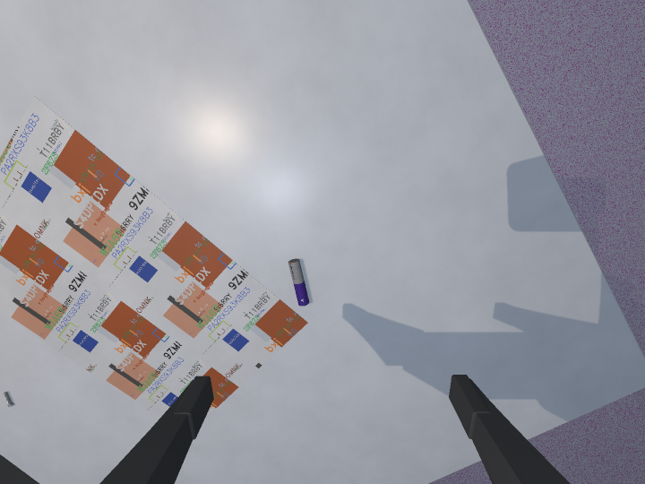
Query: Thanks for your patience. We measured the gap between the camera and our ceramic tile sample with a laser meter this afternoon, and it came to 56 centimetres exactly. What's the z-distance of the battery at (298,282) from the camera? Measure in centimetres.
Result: Roughly 25.9 cm.
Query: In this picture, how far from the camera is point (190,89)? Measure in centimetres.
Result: 22.5 cm or so.
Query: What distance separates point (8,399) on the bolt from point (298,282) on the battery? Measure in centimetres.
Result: 36.2 cm
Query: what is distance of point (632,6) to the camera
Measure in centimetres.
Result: The depth is 92.3 cm.
